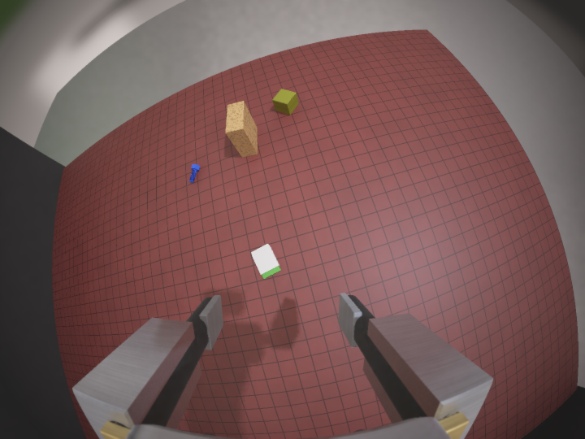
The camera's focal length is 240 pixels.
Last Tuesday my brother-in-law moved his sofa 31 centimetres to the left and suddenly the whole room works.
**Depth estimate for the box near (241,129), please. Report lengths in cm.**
About 36 centimetres

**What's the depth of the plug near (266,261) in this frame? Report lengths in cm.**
About 36 centimetres

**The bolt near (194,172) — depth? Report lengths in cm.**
About 43 centimetres

